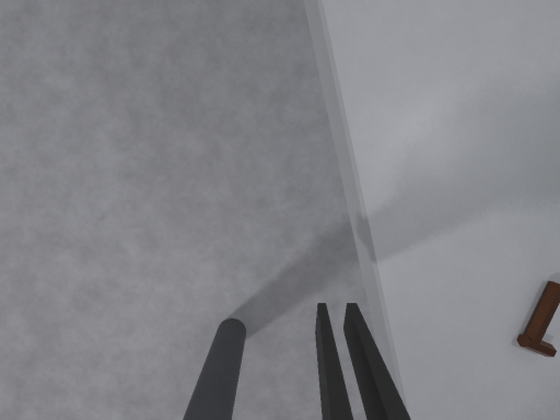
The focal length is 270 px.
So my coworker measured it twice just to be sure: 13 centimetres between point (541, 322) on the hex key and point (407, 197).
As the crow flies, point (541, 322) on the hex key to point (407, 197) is 13 centimetres.
